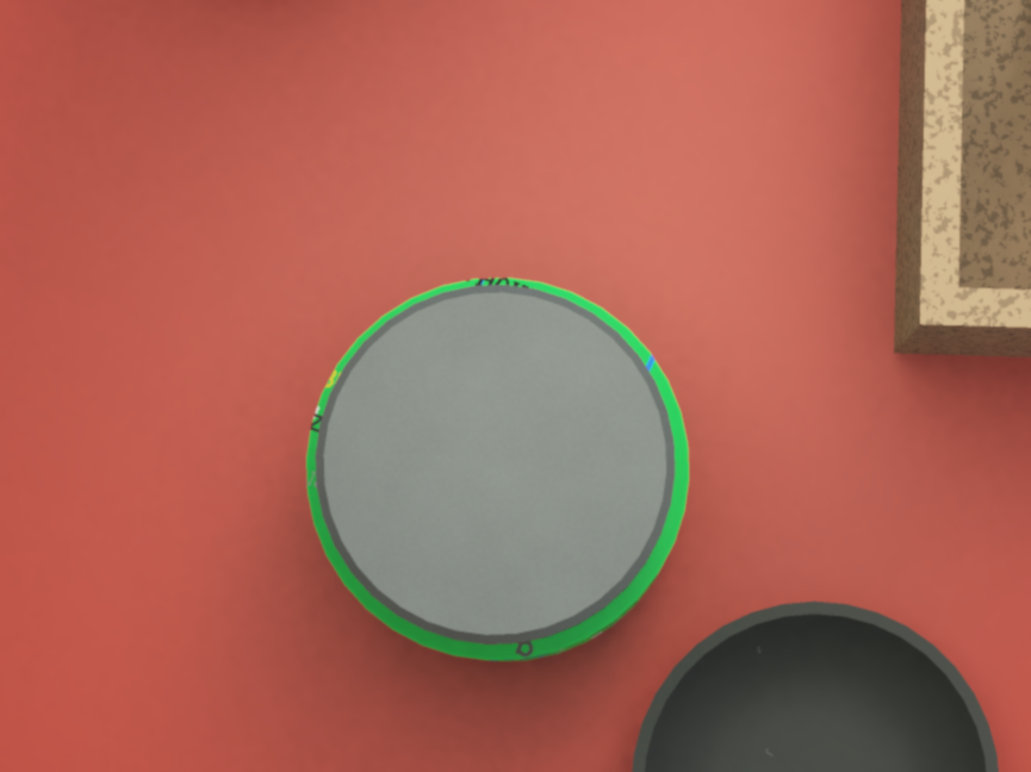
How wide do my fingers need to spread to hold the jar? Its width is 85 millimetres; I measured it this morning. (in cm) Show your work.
Physical span = 8.5 cm (from the question)
No estimate is needed, so the answer is 8.5 cm.
